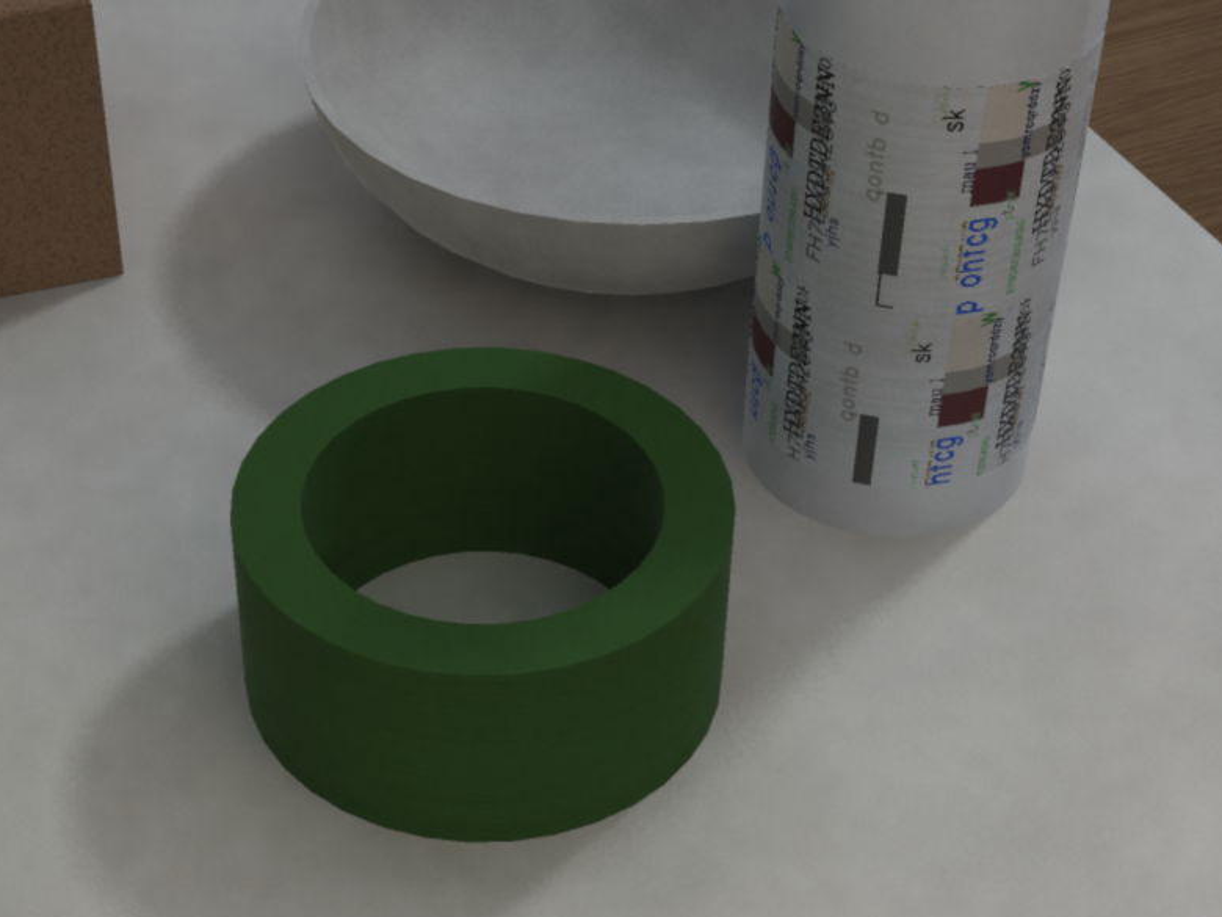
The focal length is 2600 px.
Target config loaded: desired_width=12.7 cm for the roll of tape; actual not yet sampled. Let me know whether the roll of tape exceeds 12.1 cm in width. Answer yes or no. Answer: no
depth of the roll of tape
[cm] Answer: approx. 50.6 cm
